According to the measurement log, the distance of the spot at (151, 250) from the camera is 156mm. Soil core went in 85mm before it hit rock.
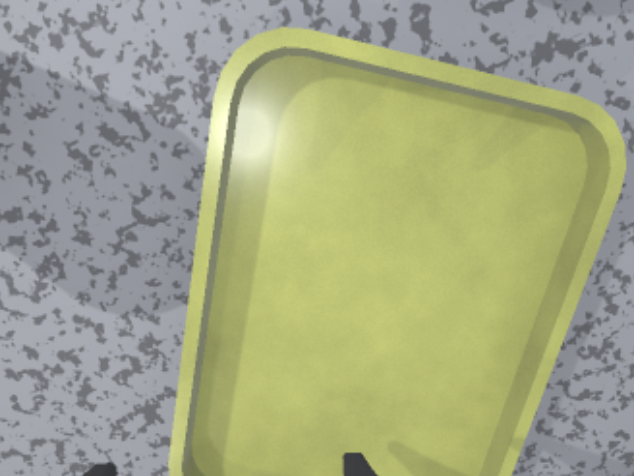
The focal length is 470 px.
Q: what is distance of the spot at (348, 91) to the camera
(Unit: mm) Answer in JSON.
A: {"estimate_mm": 144}
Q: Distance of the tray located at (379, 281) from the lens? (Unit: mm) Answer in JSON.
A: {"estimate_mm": 154}
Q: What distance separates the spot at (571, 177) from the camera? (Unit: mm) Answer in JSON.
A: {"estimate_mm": 146}
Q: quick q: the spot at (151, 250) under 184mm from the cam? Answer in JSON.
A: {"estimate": true}
